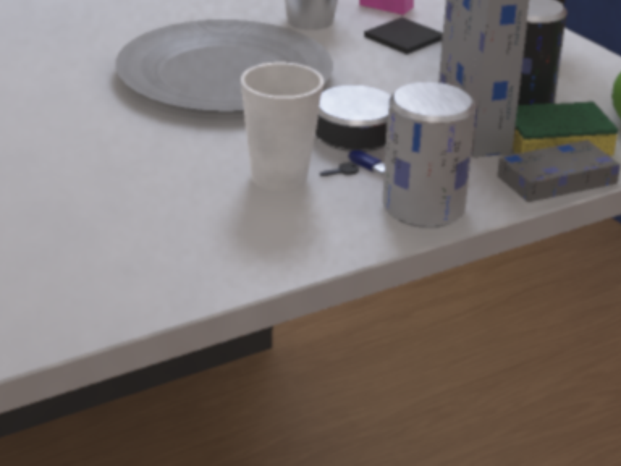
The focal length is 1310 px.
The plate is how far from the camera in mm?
Approx. 1459 millimetres
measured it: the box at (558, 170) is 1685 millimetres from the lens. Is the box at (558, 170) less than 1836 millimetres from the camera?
Yes
